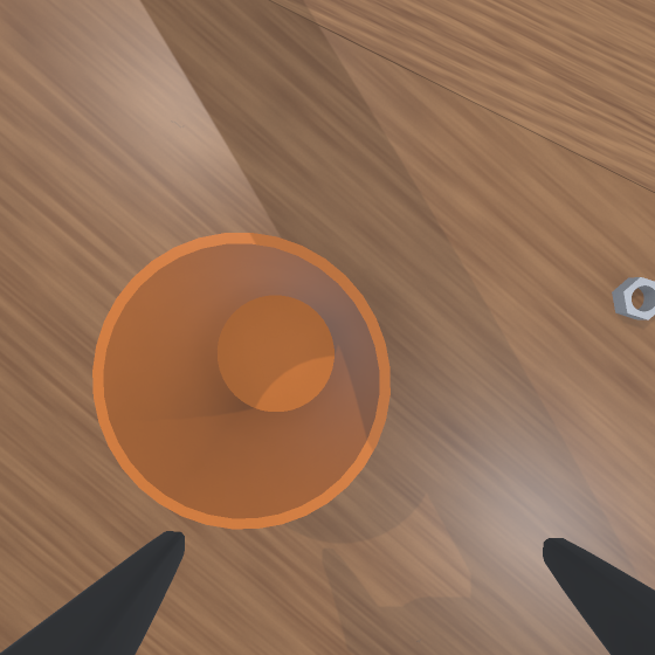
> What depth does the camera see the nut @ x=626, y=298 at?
approx. 19.3 cm
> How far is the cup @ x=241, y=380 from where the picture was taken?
approx. 20.1 cm
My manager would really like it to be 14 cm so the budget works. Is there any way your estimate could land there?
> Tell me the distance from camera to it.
approx. 20.1 cm
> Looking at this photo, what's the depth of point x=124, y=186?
approx. 20.2 cm
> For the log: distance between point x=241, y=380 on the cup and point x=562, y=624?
approx. 18.3 cm
